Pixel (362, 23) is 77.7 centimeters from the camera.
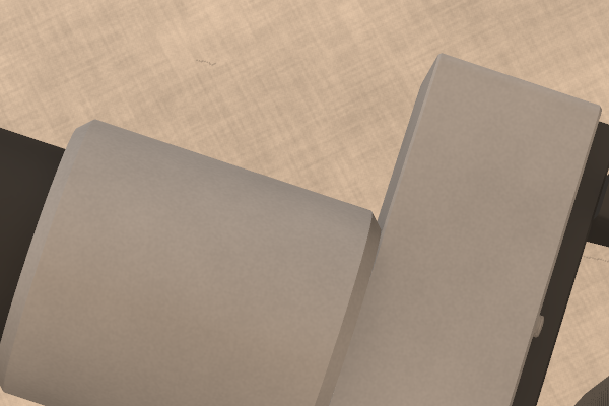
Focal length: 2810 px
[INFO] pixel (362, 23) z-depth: 77.7 centimeters
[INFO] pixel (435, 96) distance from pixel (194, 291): 5.9 centimeters
